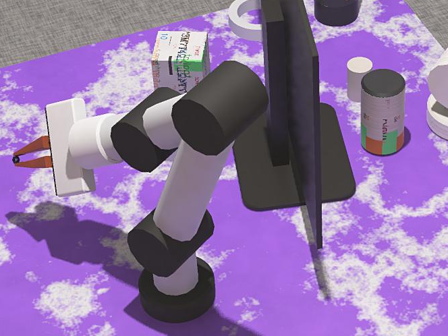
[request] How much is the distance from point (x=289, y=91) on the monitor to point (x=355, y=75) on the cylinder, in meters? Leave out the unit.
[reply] 0.23
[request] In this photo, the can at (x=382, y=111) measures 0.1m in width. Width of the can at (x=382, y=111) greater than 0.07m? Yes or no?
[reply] Yes
